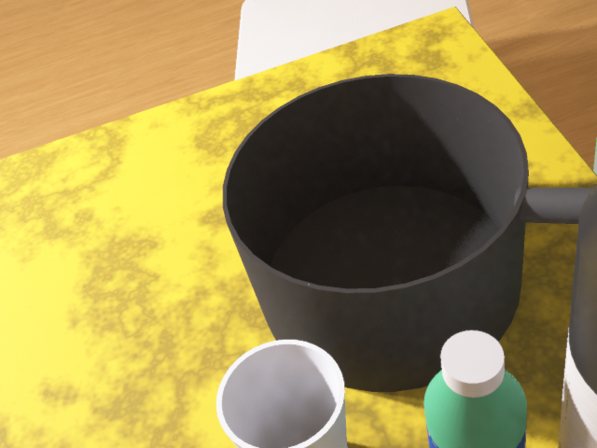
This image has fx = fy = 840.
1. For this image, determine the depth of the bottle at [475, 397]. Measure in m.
About 0.406 m.
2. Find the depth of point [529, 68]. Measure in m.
About 2.107 m.
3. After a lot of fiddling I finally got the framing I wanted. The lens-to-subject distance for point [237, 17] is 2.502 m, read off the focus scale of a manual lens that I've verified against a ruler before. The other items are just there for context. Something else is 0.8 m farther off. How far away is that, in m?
3.302 m.
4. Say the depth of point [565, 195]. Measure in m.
About 0.501 m.
